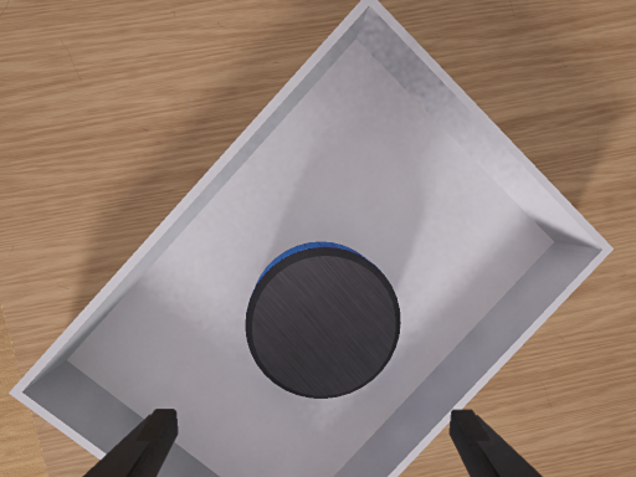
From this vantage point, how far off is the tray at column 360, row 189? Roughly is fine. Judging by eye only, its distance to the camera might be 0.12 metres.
0.22 metres
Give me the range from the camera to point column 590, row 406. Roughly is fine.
0.25 metres
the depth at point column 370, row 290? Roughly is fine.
0.19 metres
